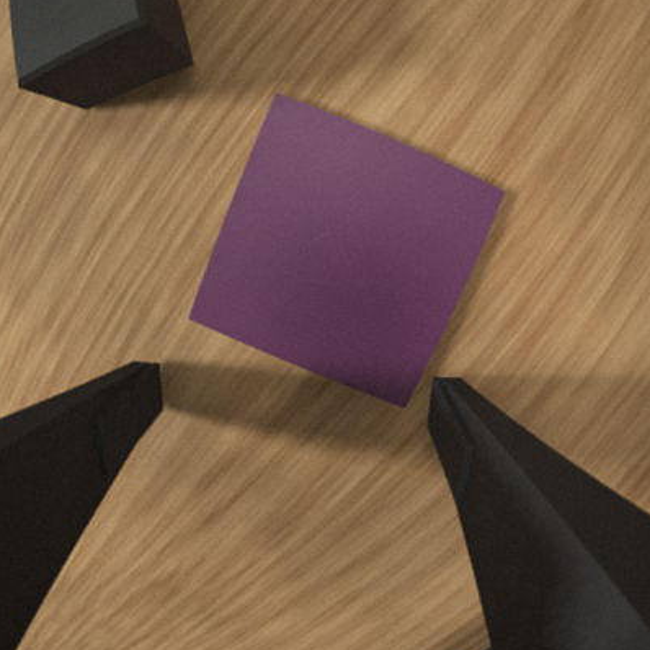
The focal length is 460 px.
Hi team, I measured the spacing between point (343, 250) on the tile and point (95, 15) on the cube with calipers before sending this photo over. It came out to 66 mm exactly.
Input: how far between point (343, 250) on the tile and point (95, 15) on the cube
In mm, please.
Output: 66 mm.
